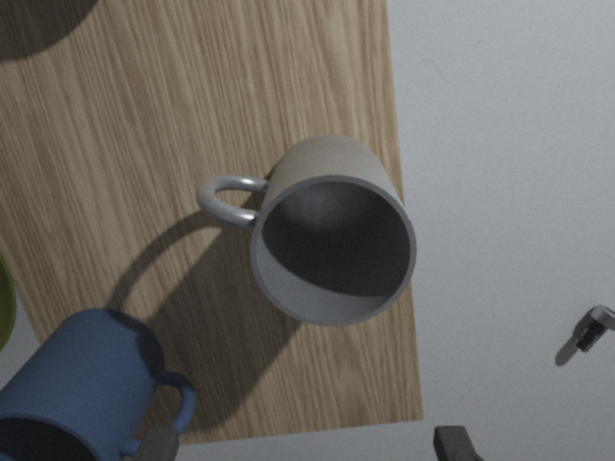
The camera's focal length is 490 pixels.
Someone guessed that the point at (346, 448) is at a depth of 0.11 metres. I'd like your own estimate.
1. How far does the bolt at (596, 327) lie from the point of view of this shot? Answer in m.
about 0.349 metres
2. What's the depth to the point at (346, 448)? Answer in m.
about 0.41 metres
